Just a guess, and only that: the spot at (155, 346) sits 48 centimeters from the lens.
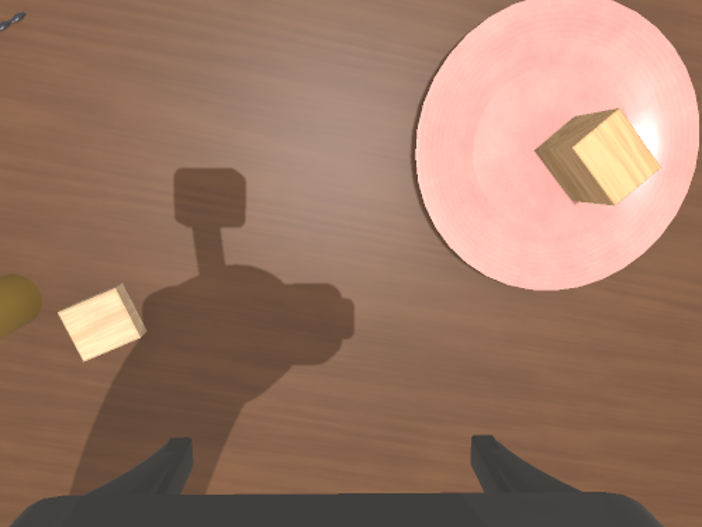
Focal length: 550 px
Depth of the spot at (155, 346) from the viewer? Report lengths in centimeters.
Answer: The spot at (155, 346) sits 40.4 centimeters from the camera.
